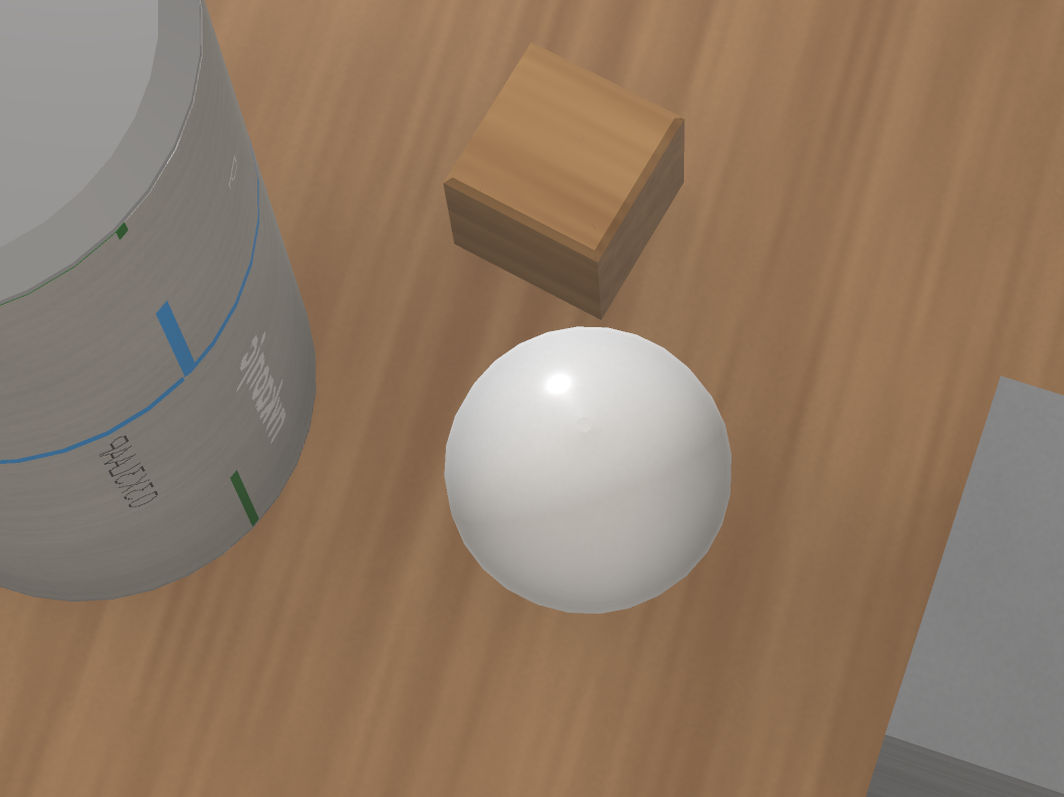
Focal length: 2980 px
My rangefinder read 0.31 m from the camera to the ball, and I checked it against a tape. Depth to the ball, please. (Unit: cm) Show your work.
Depth ~ 31.0 cm (as stated)
There's nothing to calculate: the depth is 31.0 cm.
